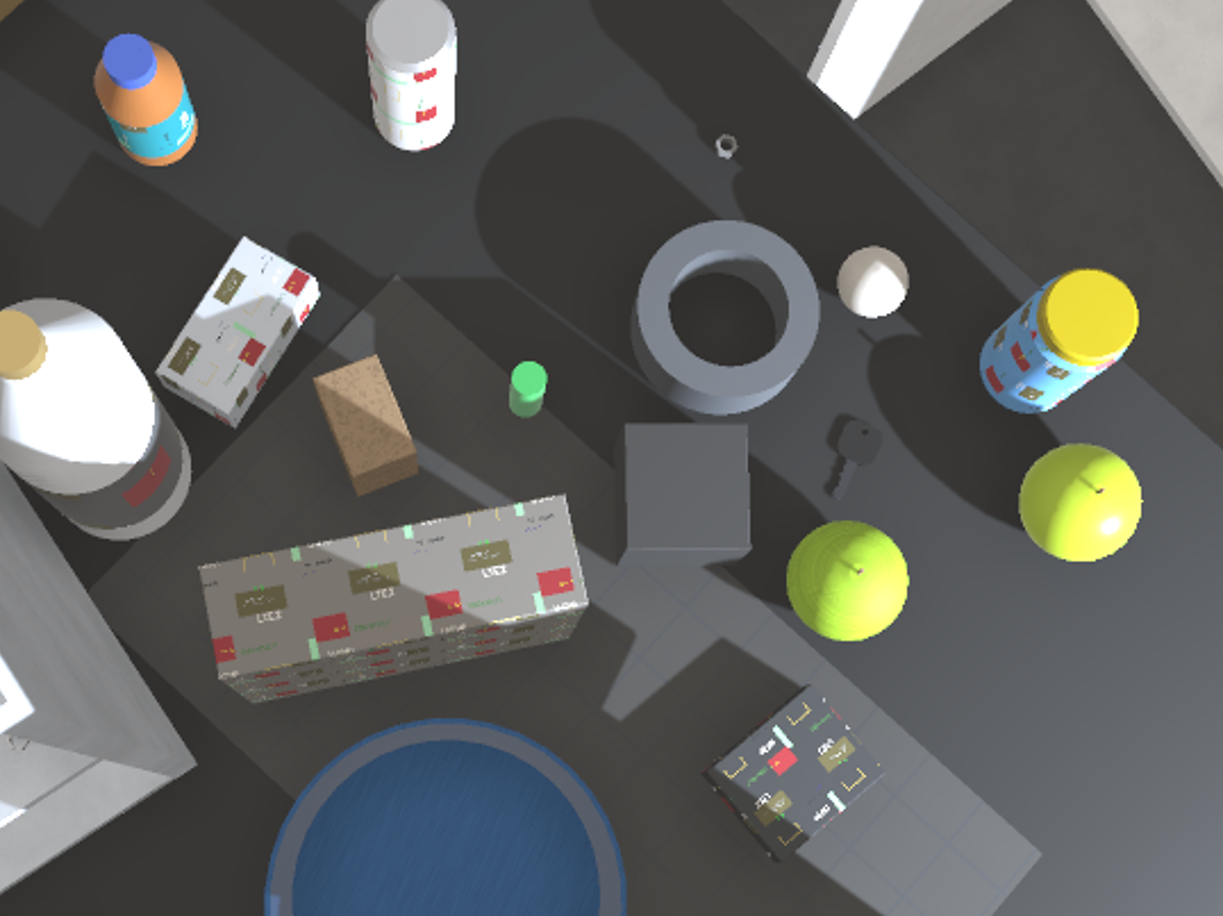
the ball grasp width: 4.1 cm
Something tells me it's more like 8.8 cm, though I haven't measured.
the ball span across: 4.1 cm
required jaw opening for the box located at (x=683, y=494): 8 cm
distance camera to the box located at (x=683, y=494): 113.2 cm
